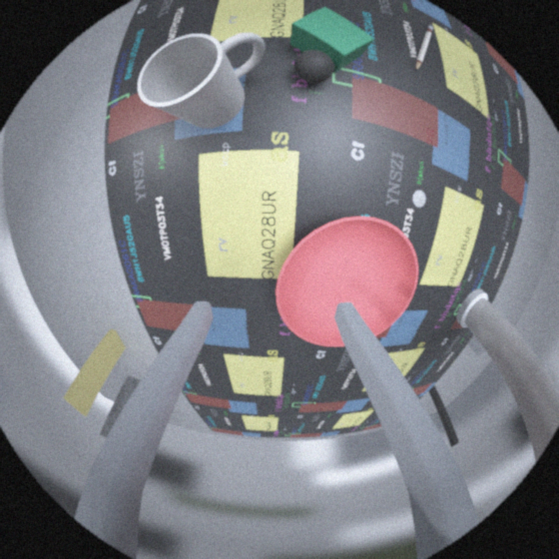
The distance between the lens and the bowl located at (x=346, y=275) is 9.5 inches.
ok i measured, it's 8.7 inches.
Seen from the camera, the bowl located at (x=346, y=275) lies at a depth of 8.7 inches.
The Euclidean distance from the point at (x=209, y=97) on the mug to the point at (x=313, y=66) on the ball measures 3.7 inches.
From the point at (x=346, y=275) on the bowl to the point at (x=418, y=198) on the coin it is 5.1 inches.
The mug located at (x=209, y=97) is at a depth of 3.3 inches.
